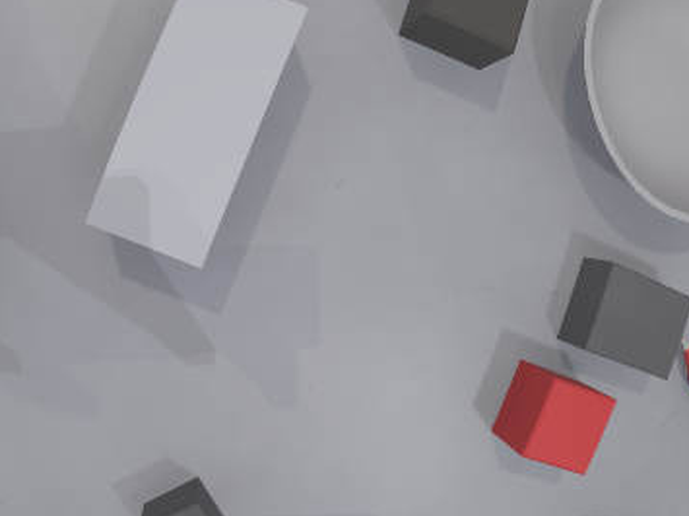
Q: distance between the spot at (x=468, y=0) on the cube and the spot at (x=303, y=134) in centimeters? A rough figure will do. About 7cm.
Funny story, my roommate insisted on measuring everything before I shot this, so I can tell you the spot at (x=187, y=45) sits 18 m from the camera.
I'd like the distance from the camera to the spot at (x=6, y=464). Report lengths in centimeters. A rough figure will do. About 21cm.
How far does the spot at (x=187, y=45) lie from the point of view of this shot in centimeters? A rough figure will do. It looks closer to 18cm, so I'd double-check that 18 m.
